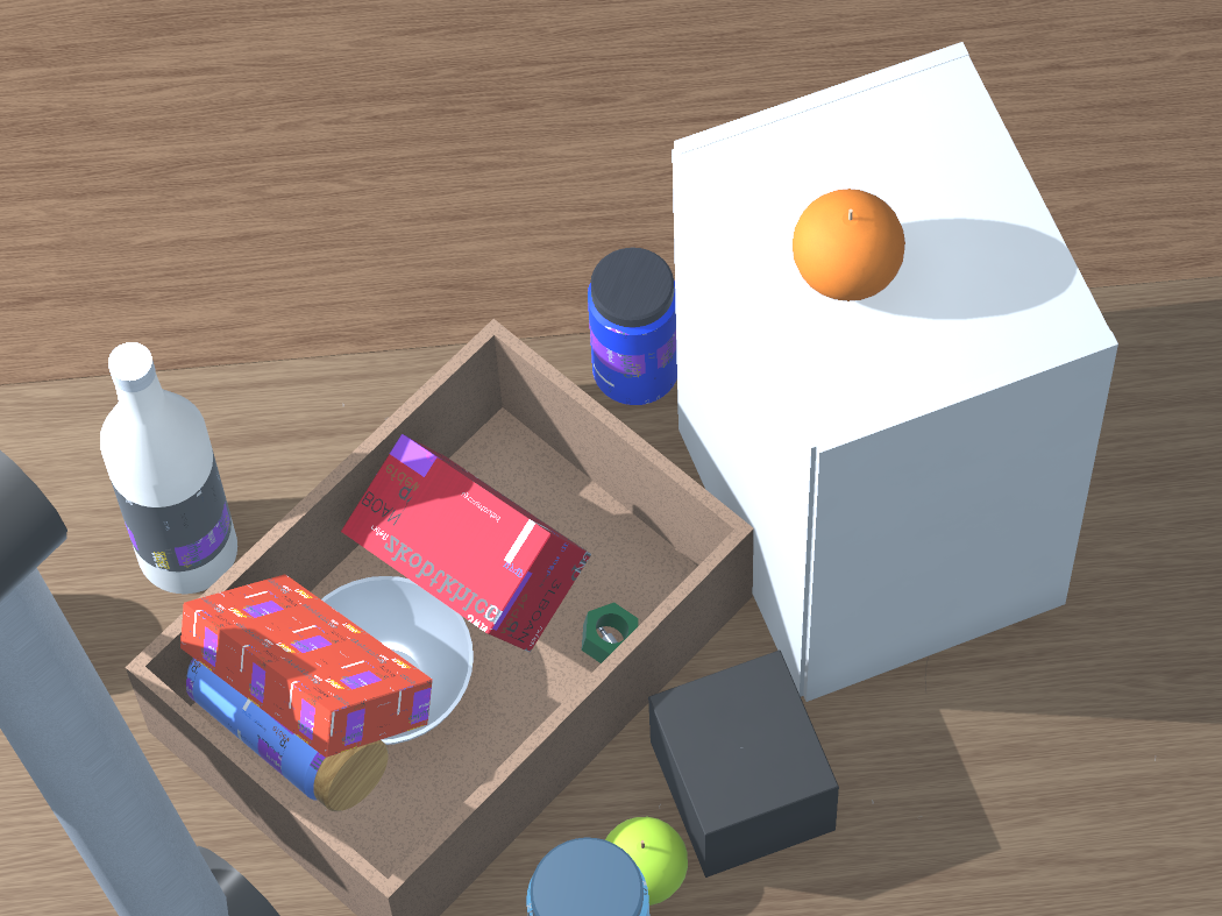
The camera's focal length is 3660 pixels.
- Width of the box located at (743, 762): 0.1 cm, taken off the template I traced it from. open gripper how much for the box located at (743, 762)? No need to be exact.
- 0.1 cm can't be right. It looks like about 0.1 metres.
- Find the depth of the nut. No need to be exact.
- 2.7 metres, roughly.
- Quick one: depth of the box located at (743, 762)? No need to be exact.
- Somewhere near 2.6 metres.
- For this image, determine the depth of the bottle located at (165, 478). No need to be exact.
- Around 2.6 metres.
